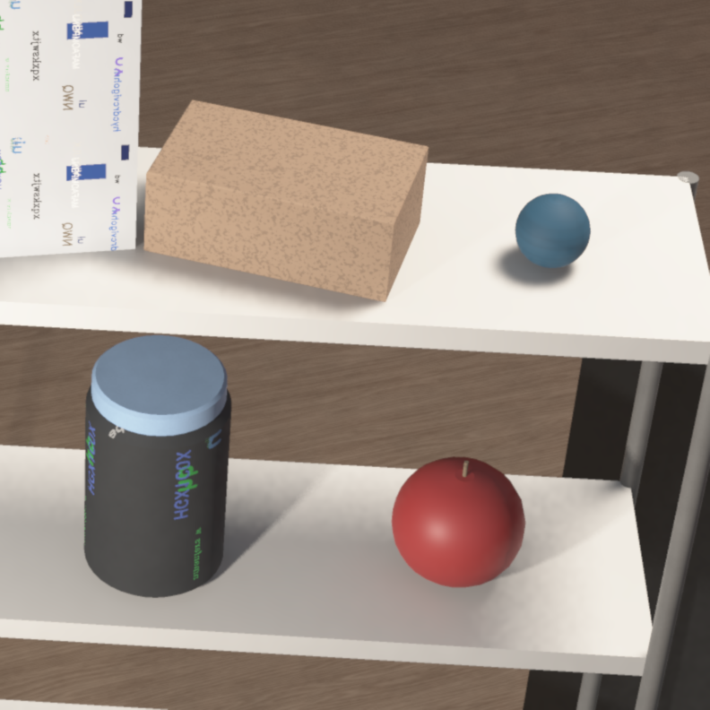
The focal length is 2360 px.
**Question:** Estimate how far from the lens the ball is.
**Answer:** 1235 mm

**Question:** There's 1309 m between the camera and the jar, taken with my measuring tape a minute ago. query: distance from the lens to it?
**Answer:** I think there's been a mix-up: it looks like 1309 mm, not 1309 m.

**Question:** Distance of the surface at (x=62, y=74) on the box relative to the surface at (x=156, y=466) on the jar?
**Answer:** 241 mm

